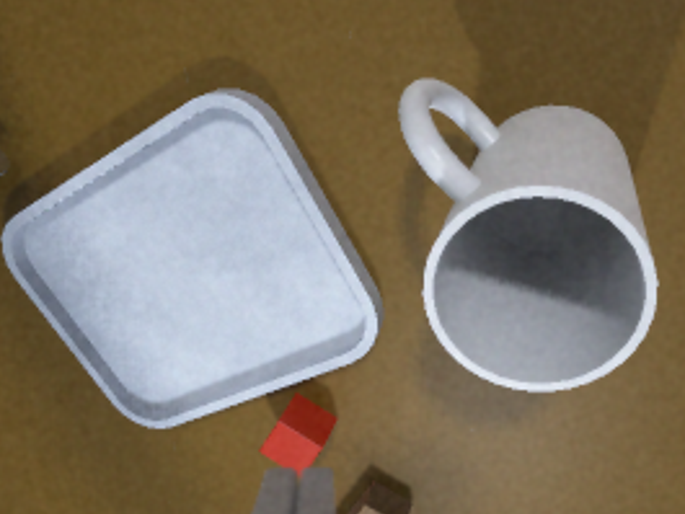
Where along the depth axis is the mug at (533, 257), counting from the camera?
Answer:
11.5 inches
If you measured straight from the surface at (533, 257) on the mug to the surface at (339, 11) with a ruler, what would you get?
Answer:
5.3 inches
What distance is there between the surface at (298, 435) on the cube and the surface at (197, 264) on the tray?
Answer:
4.2 inches
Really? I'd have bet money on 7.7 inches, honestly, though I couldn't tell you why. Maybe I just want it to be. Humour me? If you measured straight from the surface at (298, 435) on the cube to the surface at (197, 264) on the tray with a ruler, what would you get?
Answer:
4.2 inches
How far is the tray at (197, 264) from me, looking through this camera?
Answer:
14.1 inches
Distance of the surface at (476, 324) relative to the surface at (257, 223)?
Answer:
5.9 inches
